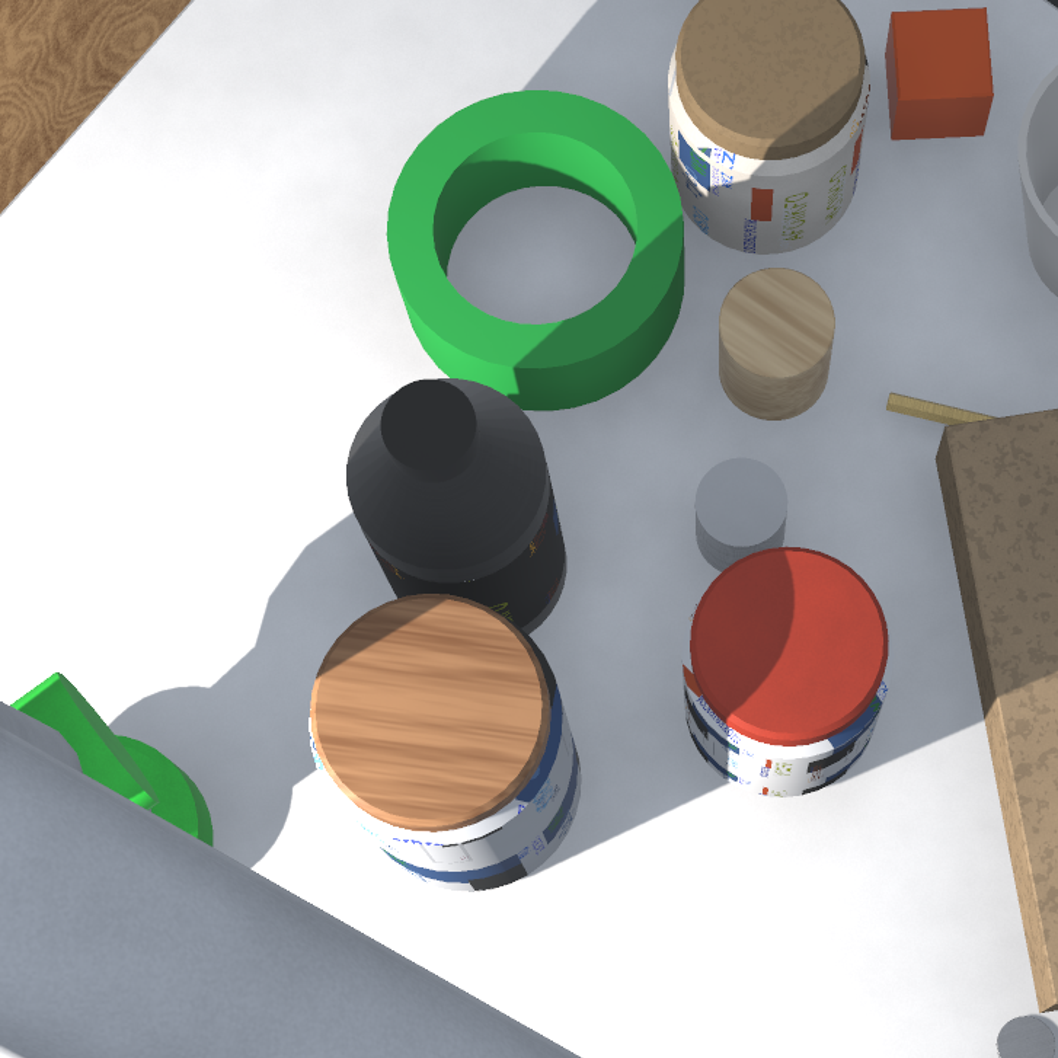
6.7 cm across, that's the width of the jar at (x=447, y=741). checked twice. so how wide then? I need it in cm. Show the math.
Physical size ~ 6.7 cm, as given
No estimate is needed, so the answer is 6.7 cm.
